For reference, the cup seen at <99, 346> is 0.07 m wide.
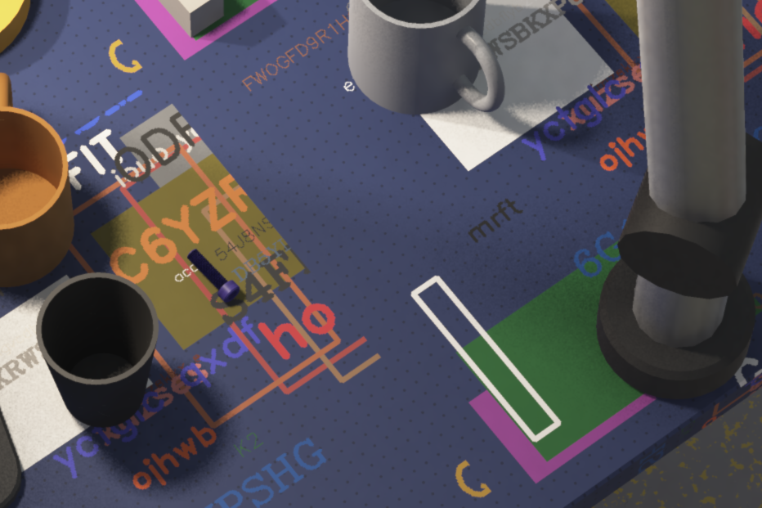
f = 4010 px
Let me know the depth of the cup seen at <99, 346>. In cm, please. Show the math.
Physical size ≈ 7.0 cm, as given
Edge pixels: (50, 371), (158, 322)
Apparent size = √((158 − 50)² + (371 − 322)²) = 119 px
Distance from the camera = focal length × physical size ÷ apparent size = 4010 × 7.0 ÷ 119 = 235.9 cm
